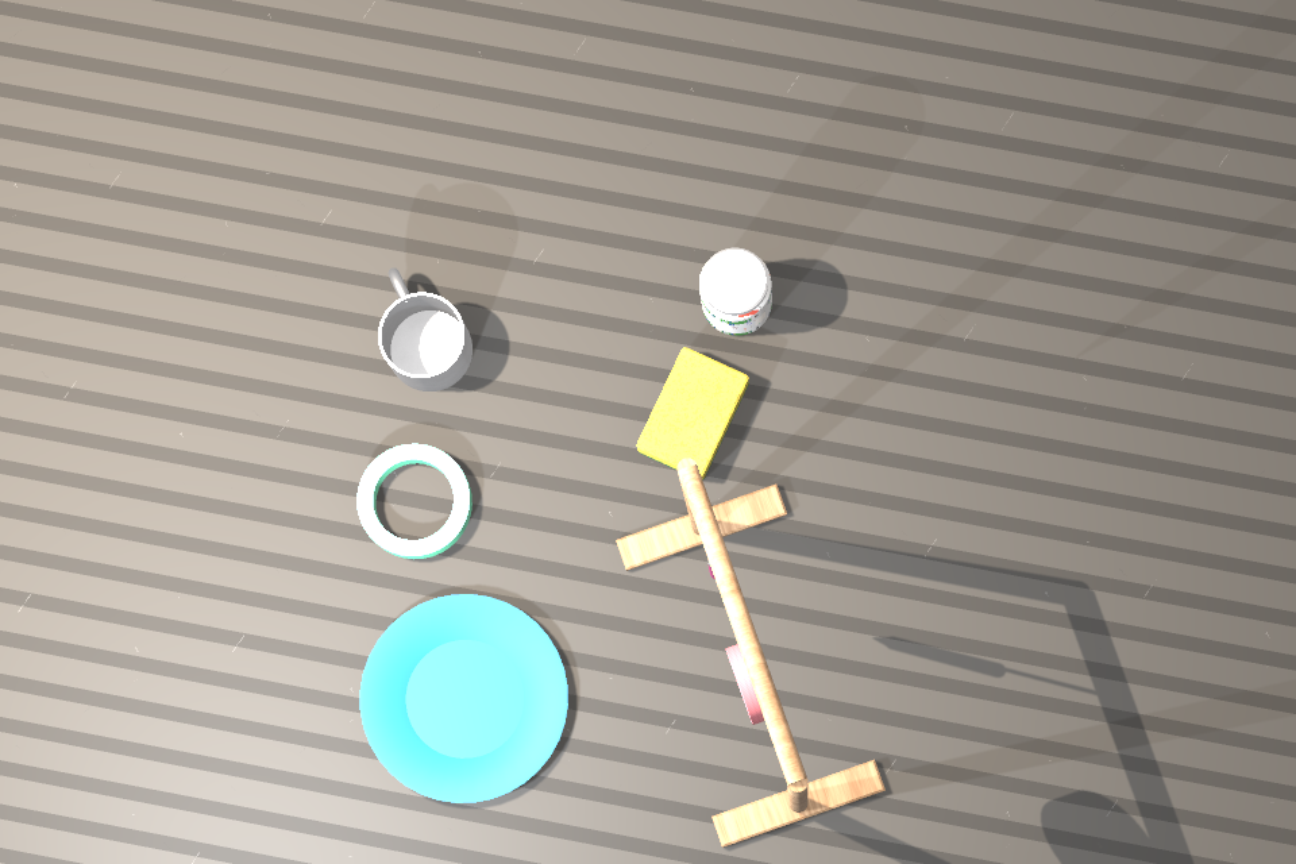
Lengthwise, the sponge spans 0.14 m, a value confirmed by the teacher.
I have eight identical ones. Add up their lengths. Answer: 1.12 m
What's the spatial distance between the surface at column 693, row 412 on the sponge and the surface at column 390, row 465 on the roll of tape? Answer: 0.37 m
